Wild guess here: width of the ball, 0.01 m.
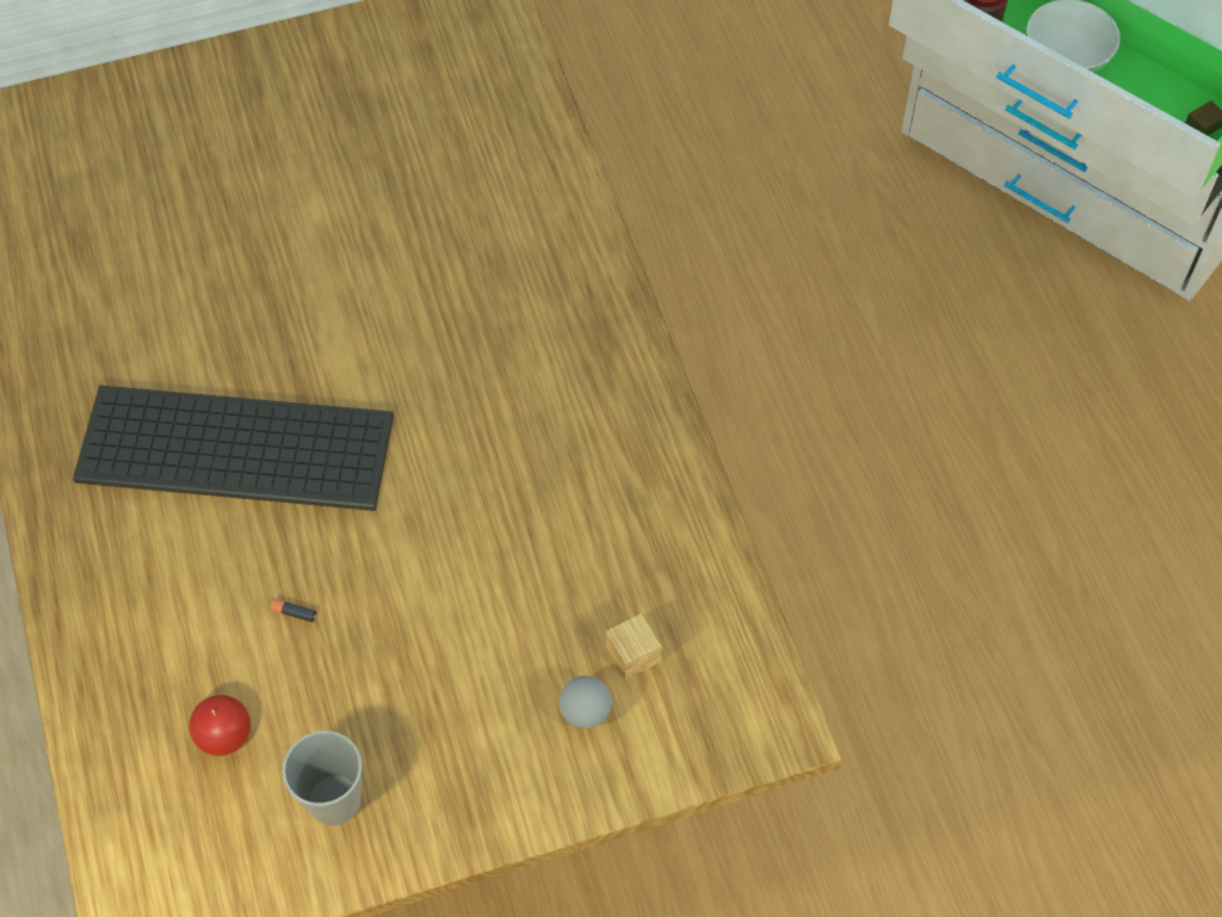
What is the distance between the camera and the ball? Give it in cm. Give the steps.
Real size ≈ 5.4 cm
Opposite edges: (560, 702), (610, 702)
Size in pixels = 610 - 560 = 50 px
Focal length ≈ 1900 px
Depth = focal length * real size / size in pixels = 1900 * 5.4 / 50 = 205.2 cm
